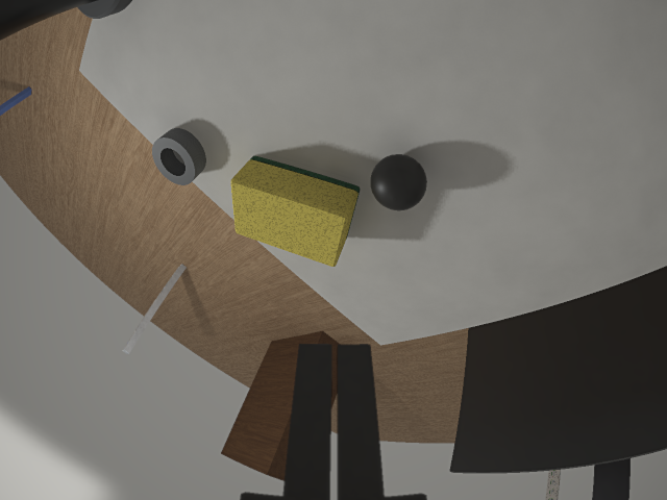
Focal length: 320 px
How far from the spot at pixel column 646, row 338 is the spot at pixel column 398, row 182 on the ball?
22 inches
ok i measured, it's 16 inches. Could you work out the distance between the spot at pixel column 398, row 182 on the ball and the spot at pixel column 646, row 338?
16 inches
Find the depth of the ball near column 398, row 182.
5.7 inches
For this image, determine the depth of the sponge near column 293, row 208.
6.8 inches
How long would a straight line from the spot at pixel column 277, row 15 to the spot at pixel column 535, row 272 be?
8.5 inches
